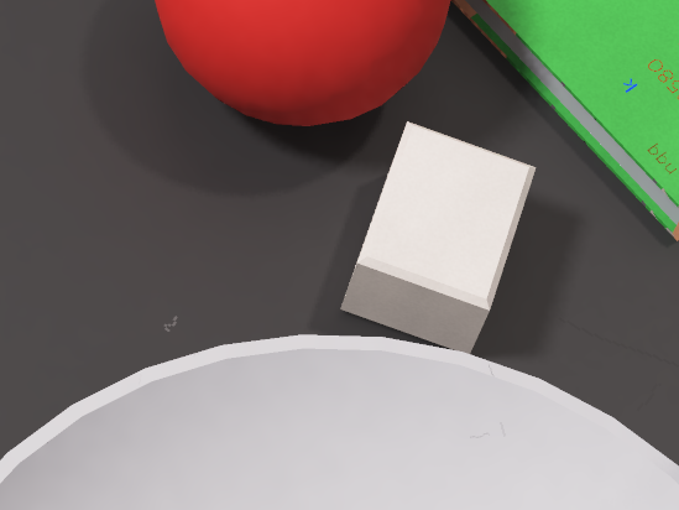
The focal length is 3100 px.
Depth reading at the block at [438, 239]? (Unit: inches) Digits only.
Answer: 24.8
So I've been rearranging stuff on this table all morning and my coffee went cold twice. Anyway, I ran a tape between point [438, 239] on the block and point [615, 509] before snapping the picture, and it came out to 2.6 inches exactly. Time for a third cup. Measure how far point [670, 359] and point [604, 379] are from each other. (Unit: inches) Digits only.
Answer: 0.6
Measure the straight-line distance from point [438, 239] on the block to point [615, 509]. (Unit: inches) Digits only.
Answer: 2.6
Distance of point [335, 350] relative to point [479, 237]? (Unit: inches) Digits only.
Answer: 1.8
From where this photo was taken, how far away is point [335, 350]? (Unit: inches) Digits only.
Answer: 23.3
